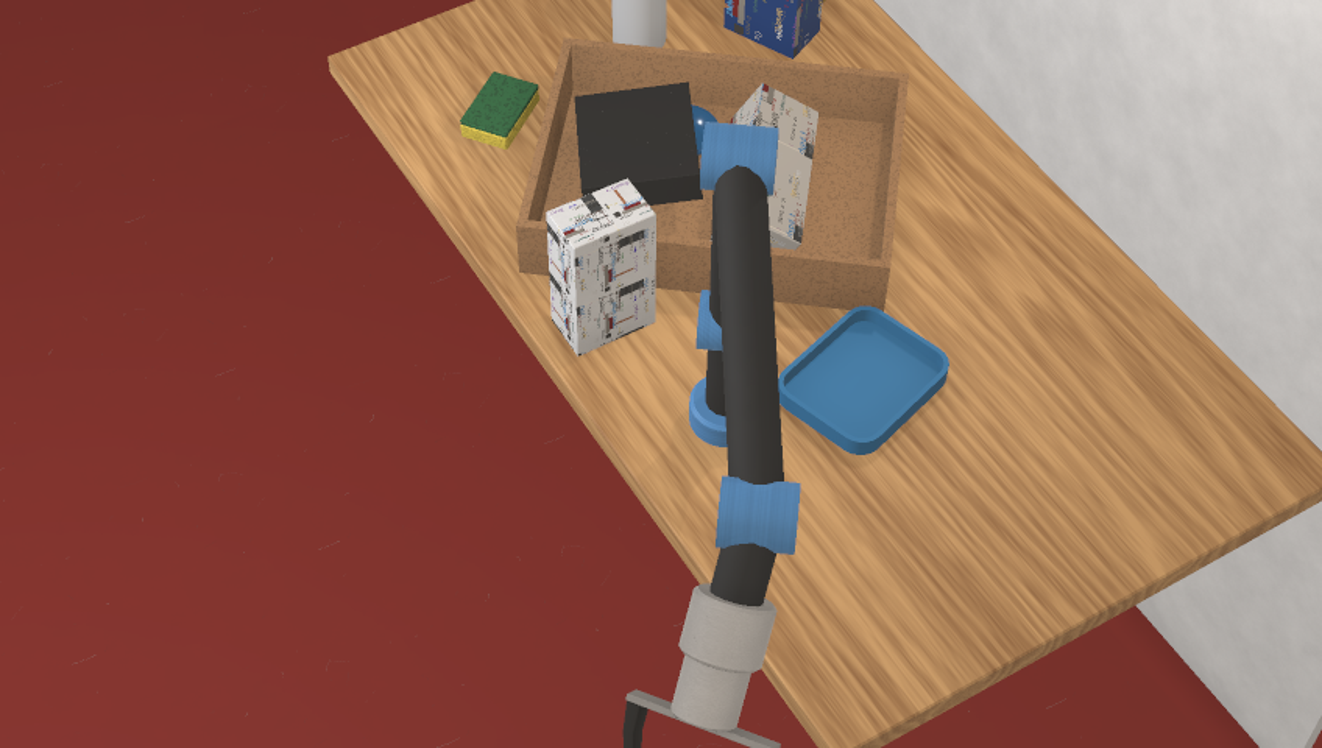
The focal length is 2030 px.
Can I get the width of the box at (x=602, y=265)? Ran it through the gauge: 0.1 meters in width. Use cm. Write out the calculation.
Physical size ≈ 10.0 cm (given)
There's nothing to calculate: the width is 10.0 cm.
